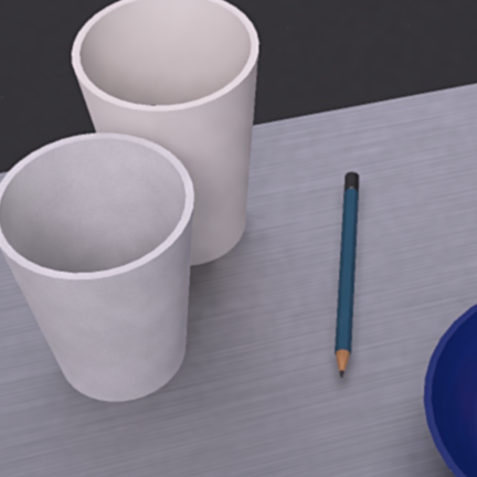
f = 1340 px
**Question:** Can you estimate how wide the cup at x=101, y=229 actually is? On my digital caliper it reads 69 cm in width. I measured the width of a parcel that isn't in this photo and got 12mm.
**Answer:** About 69mm, going by the photo. Is 69 cm a typo?

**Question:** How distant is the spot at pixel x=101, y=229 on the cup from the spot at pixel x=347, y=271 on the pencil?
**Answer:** 109mm

